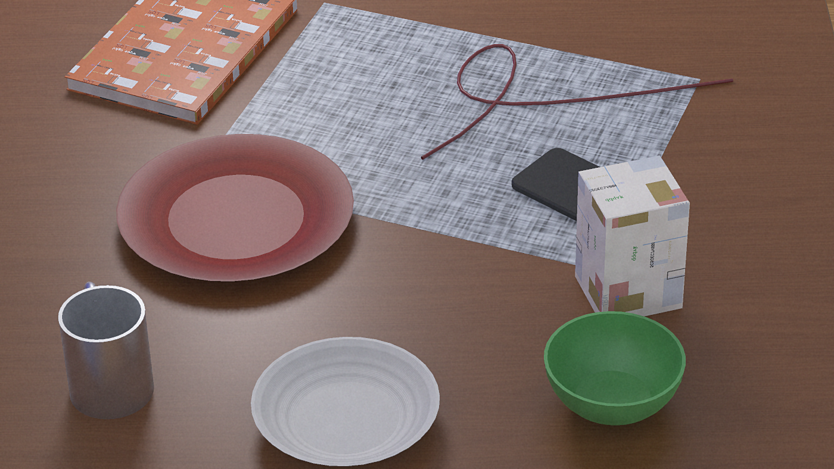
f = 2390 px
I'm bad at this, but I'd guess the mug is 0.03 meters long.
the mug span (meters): 0.11
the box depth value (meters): 2.06
